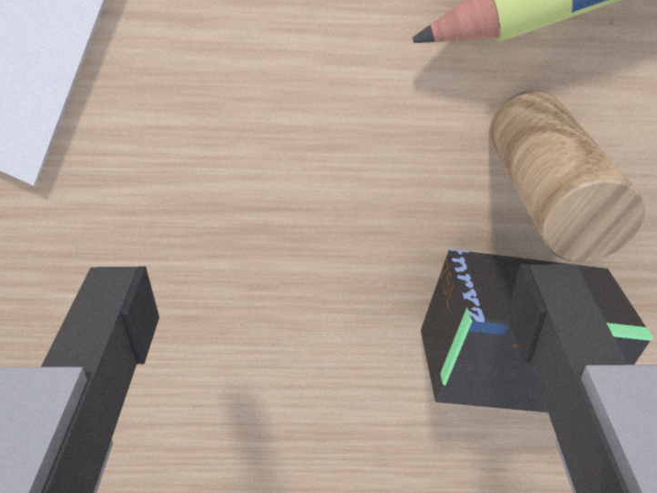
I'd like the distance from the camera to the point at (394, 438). About 28.2 cm from the camera.
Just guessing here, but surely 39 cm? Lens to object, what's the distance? 28.2 cm or so.
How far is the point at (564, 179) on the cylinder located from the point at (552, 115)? About 3.2 cm, straight-line.
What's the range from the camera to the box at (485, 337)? Roughly 18.9 cm.
